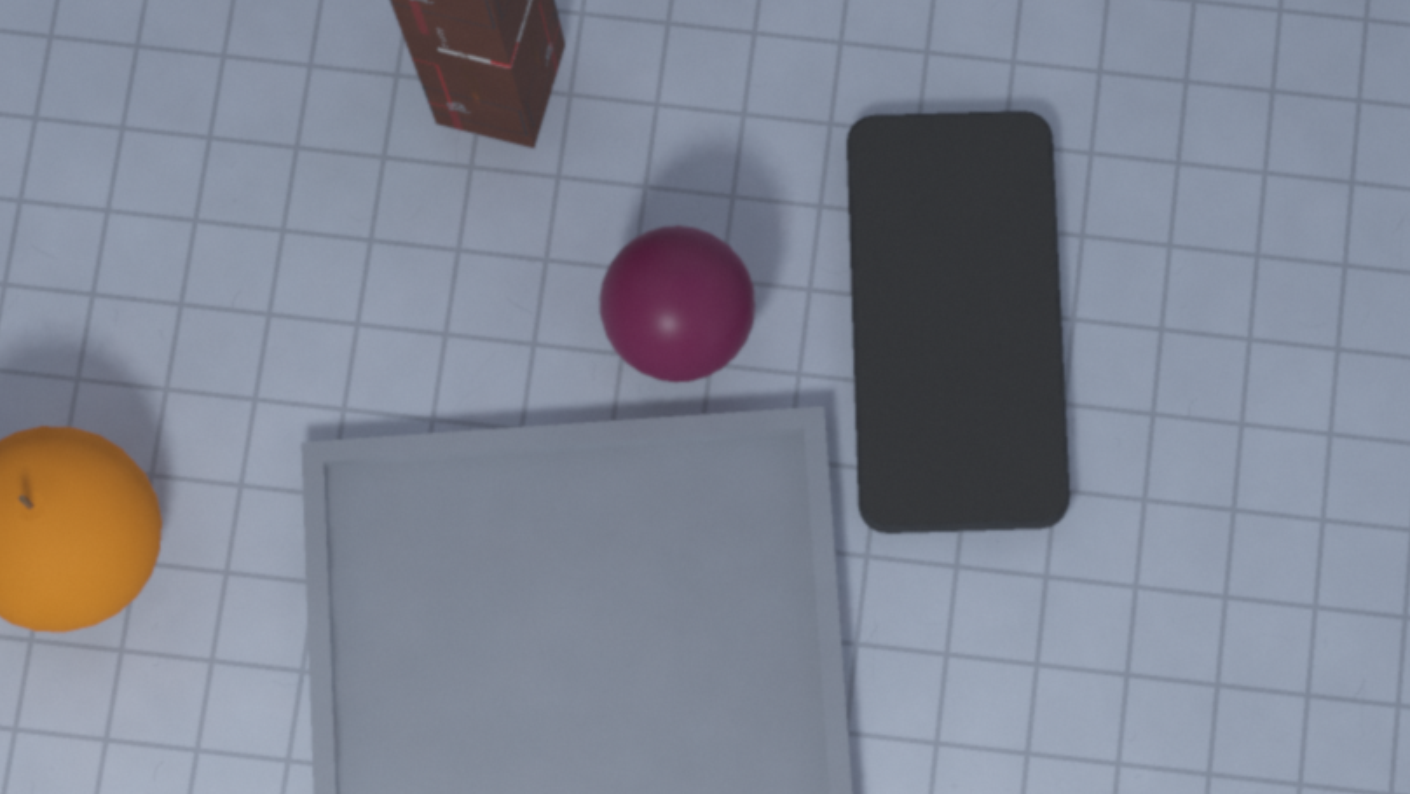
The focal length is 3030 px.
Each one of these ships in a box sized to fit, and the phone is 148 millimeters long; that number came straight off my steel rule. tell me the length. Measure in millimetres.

148mm.

